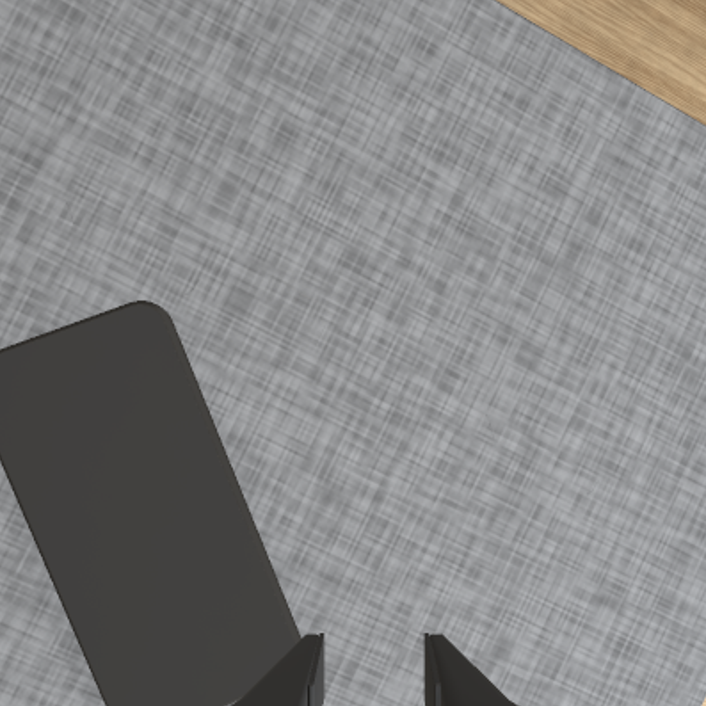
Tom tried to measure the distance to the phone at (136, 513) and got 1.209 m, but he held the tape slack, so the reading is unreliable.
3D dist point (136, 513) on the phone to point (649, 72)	1.333 m.
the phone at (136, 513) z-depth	0.209 m.
